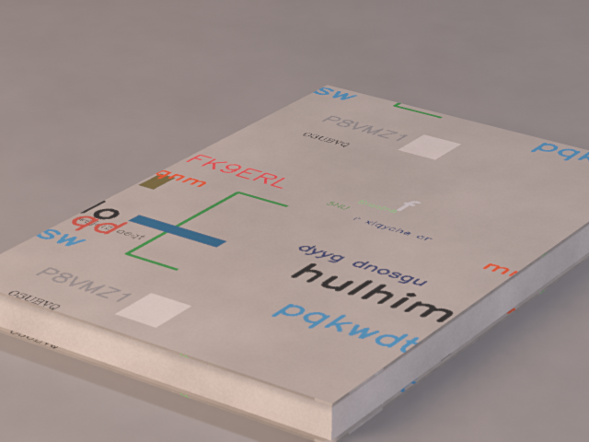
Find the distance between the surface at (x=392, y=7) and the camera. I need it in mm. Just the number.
1132
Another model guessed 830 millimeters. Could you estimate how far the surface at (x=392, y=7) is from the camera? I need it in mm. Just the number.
1132
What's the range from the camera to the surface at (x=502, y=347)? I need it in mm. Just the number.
798
